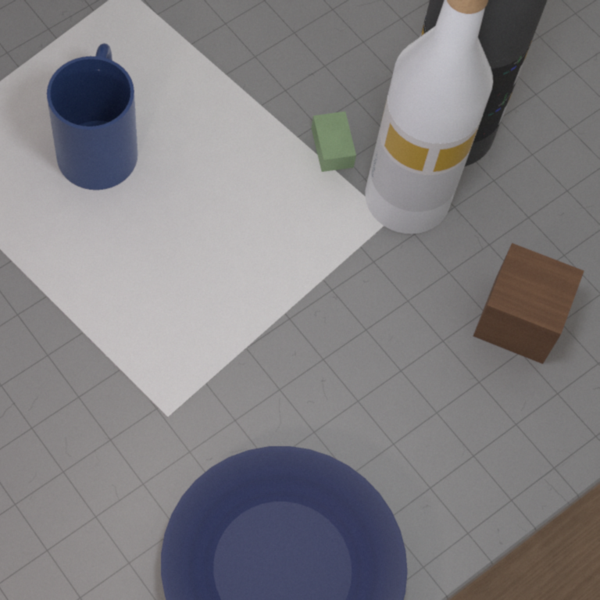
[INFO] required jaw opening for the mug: 0.07 m
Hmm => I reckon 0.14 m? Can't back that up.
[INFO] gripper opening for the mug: 0.07 m
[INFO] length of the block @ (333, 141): 0.05 m
